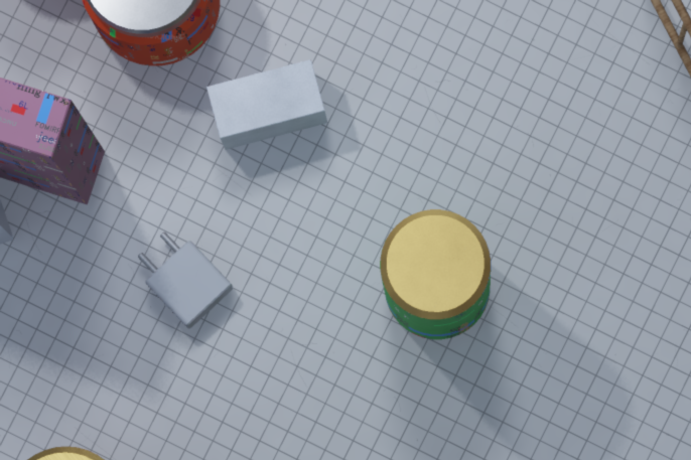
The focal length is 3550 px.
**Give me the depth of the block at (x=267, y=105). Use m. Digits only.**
2.19

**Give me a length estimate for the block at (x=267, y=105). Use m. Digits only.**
0.07

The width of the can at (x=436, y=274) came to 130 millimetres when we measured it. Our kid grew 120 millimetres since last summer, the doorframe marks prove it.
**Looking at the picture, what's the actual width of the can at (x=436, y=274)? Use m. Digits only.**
0.13

